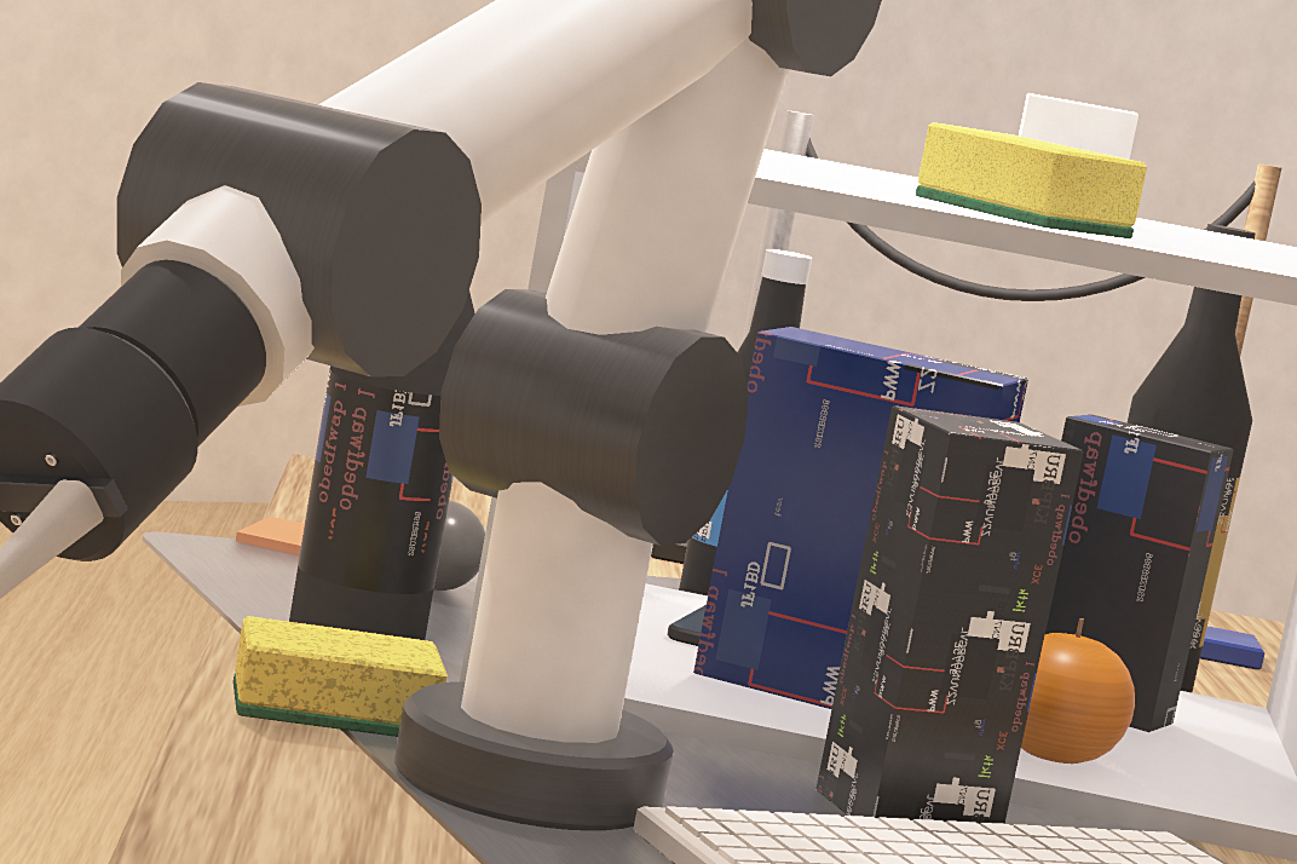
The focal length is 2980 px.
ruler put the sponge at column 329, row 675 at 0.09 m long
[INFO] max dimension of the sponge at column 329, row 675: 0.09 m.
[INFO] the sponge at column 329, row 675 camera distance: 1.47 m.
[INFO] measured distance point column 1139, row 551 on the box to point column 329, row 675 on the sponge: 0.52 m.
